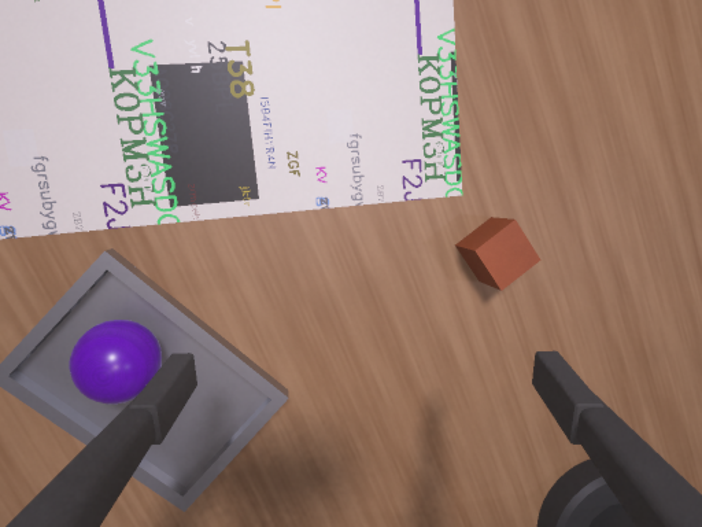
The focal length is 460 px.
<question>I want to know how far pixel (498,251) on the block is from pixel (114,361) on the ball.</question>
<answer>about 19.3 centimetres</answer>
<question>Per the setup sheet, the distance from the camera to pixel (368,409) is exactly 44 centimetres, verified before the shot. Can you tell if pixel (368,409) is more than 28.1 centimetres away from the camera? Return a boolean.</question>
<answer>true</answer>
